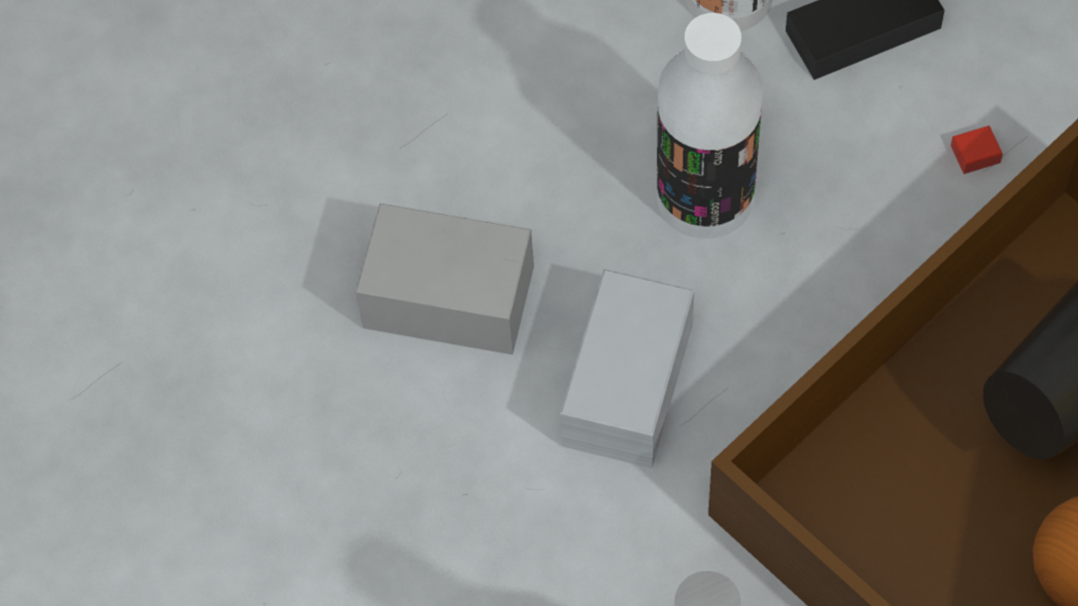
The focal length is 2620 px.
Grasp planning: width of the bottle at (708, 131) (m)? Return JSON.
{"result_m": 0.06}

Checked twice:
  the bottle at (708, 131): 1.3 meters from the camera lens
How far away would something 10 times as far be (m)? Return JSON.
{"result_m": 13}

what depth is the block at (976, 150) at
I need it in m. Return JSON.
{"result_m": 1.41}

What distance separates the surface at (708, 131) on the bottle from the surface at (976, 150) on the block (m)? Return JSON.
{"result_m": 0.18}

